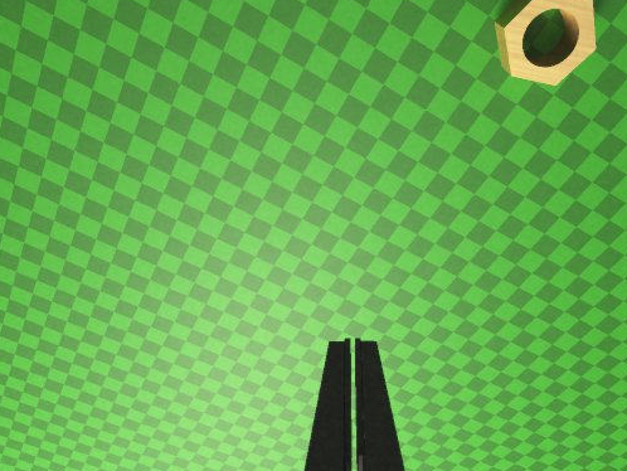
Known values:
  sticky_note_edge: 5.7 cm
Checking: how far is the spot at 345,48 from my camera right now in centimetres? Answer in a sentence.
Measured from the camera, the spot at 345,48 is 21.7 cm away.
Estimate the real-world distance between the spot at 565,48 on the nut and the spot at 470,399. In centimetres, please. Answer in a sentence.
As the crow flies, the spot at 565,48 on the nut to the spot at 470,399 is 21.6 cm.
